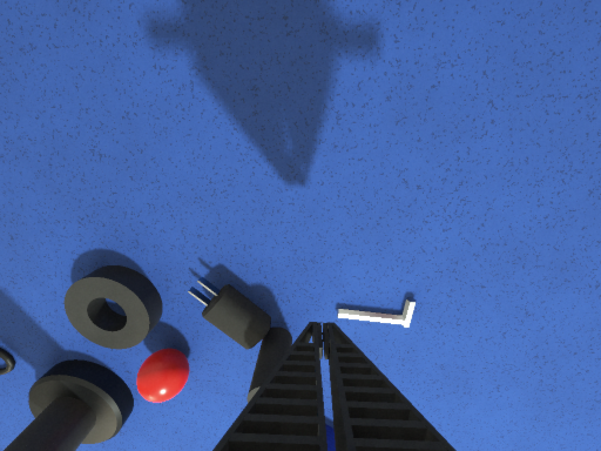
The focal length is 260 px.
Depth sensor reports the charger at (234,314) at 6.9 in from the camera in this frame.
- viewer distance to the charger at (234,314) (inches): 6.9
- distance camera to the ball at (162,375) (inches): 7.3
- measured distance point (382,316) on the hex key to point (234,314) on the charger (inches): 4.1
